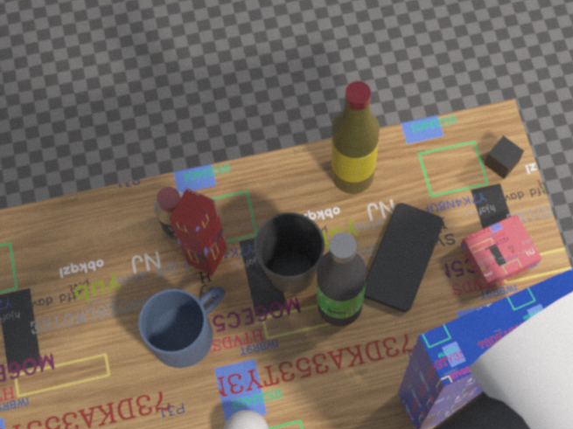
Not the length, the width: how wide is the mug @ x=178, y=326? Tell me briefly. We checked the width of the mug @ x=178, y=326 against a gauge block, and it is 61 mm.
61 mm

